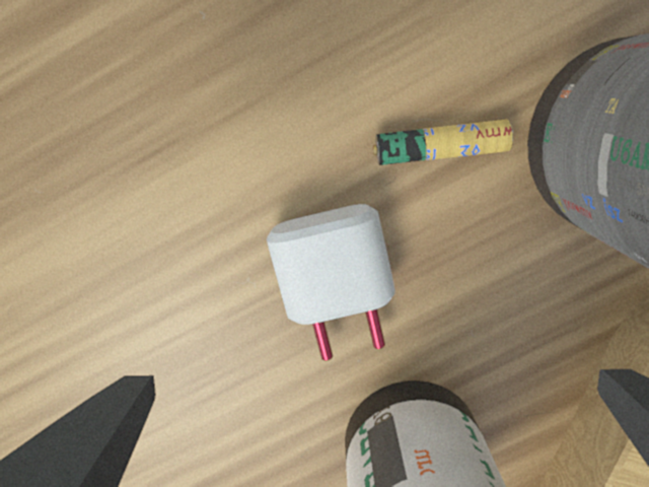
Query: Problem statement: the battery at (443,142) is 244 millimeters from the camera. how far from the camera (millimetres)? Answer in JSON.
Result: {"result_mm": 244}
